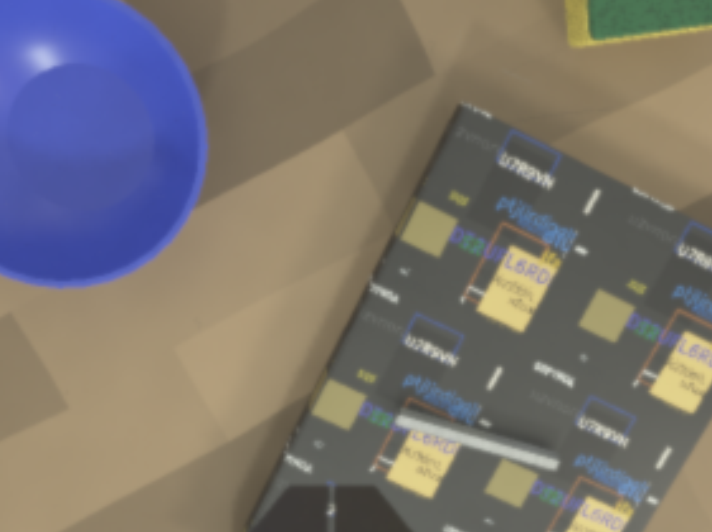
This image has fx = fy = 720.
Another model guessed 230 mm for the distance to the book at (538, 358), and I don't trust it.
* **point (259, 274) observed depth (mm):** 326
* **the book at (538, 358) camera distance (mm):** 315
